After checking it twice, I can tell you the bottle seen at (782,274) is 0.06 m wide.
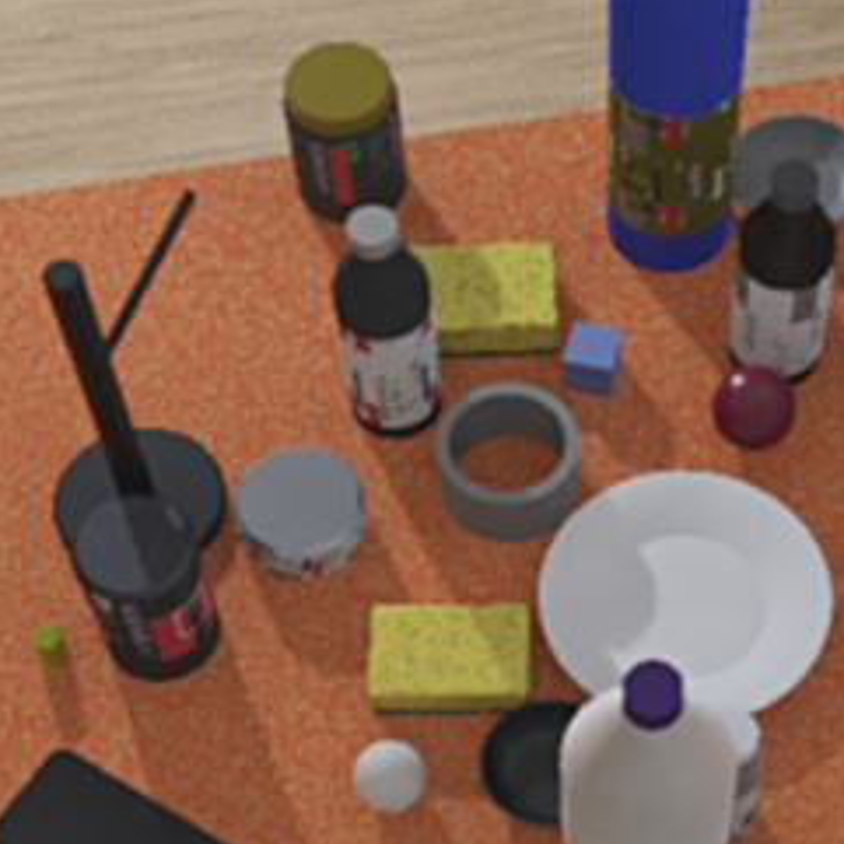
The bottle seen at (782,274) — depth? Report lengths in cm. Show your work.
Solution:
Physical size ≈ 6.0 cm (your figure)
Edges: (736, 265), (830, 276)
Size in the image = √((830 − 736)² + (276 − 265)²) = 95 px
Focal length ≈ 2160 px
Distance = focal length × physical size ÷ size in the image = 2160 × 6.0 ÷ 95 = 136.4 cm
